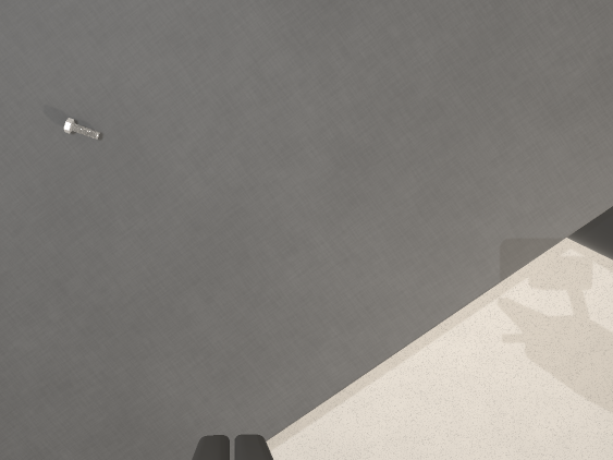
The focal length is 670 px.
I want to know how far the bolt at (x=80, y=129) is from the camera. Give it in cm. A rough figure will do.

about 39 centimeters

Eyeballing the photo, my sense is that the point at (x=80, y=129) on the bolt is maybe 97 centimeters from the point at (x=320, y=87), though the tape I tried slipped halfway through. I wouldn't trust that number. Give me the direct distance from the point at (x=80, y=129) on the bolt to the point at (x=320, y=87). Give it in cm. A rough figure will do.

about 15 centimeters

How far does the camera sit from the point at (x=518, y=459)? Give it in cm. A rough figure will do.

about 151 centimeters

